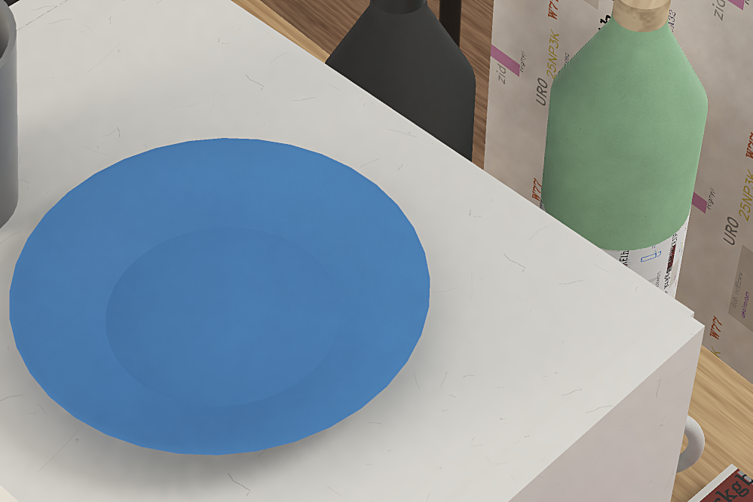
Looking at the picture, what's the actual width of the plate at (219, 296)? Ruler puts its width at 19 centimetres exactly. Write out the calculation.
True span = 19.0 cm, as given
Answer: 19.0 cm
